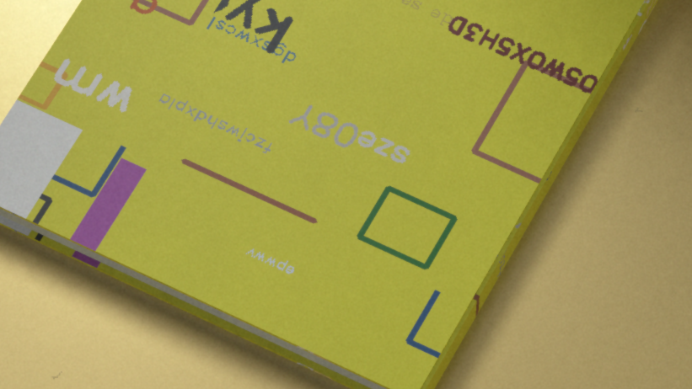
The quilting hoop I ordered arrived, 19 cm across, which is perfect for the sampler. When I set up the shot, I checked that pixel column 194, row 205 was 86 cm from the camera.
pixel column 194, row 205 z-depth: 86 cm
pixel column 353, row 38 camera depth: 88 cm
